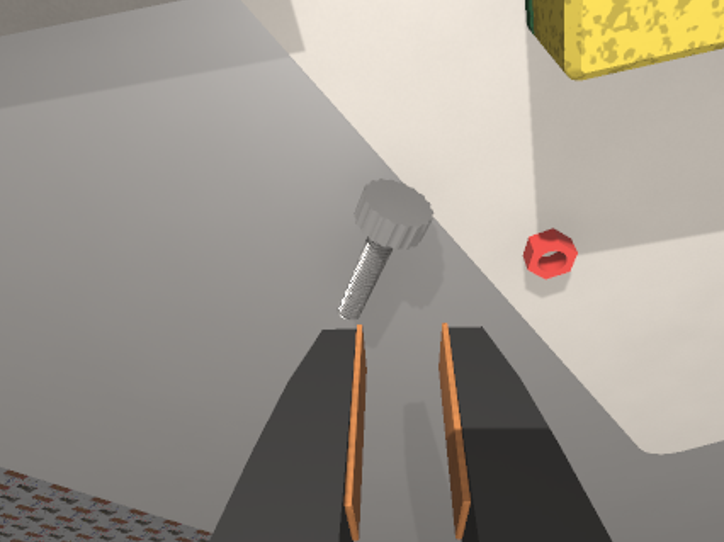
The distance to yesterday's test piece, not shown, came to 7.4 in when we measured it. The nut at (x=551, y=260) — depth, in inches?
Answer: 5.1 in
